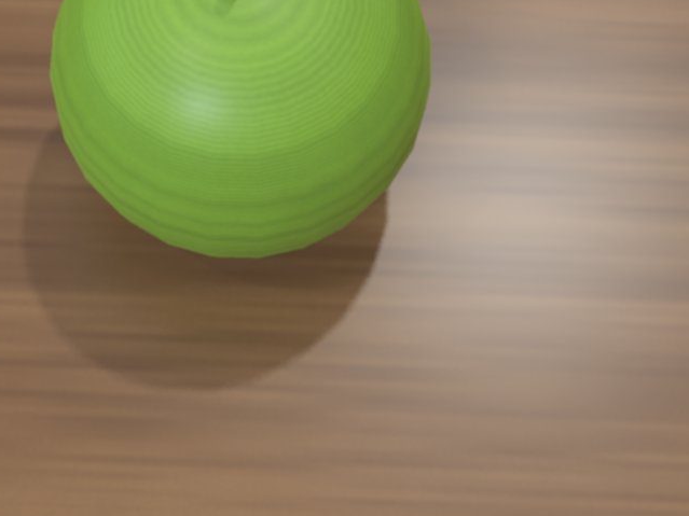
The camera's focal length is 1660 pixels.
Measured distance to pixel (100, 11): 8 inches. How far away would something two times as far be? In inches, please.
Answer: 16 inches
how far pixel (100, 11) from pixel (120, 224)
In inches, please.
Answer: 1.7 inches
